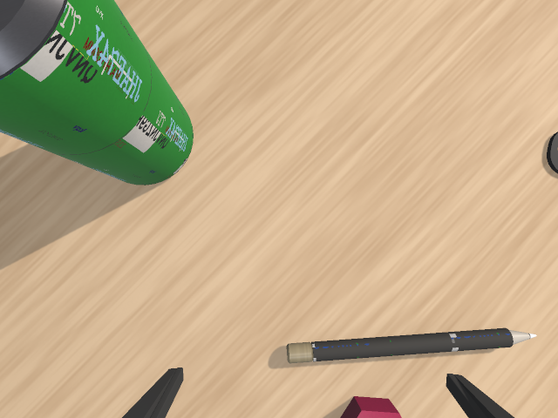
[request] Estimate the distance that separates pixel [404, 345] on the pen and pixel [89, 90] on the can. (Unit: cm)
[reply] 17.8 cm.
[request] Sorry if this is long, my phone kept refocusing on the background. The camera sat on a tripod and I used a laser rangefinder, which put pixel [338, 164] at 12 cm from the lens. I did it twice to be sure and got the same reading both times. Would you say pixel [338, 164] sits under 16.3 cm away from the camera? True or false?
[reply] True.
